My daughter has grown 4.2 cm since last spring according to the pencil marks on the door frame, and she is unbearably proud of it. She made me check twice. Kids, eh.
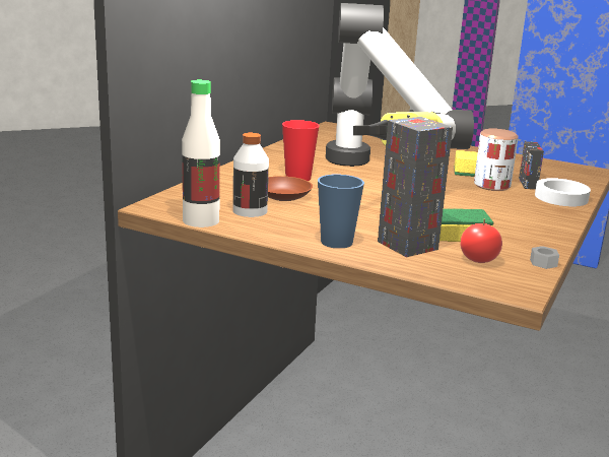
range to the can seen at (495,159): 153.9 cm
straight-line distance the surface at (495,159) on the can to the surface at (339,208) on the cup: 46.6 cm
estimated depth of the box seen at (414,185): 118.3 cm
